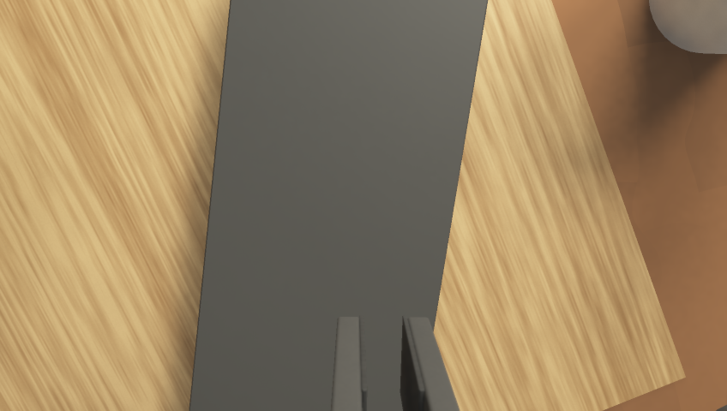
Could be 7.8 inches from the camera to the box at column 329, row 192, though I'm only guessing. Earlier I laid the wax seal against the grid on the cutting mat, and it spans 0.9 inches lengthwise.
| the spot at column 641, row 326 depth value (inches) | 11.7 |
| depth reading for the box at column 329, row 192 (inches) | 10.2 |
